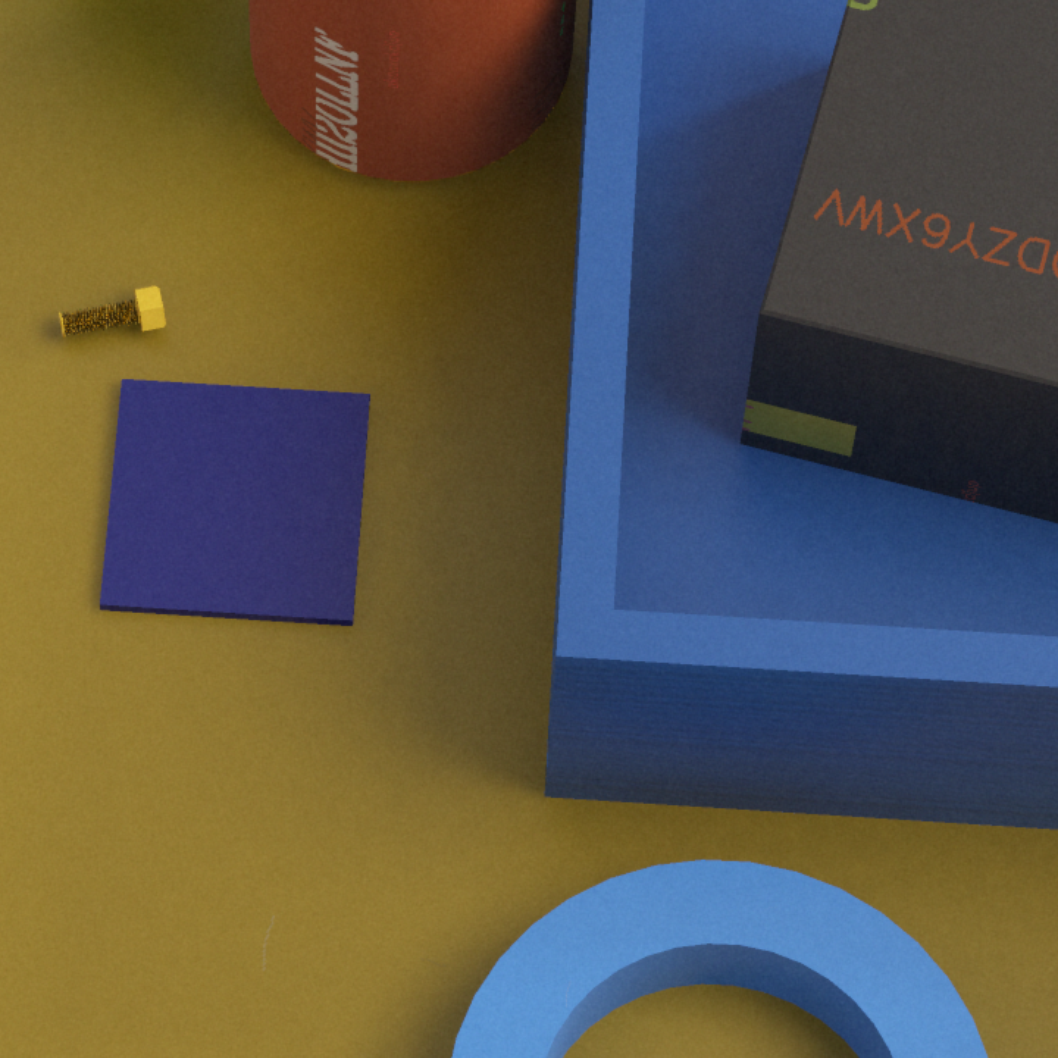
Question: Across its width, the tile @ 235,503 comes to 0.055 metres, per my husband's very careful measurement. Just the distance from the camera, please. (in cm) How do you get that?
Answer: True span ≈ 5.5 cm (your figure)
Endpoints: (111, 494), (360, 510)
Span in the image = √((360 − 111)² + (510 − 494)²) = 250 px
Focal length ≈ 5410 px
Distance = focal length × true span / span in the image = 5410 × 5.5 / 250 = 119.0 cm
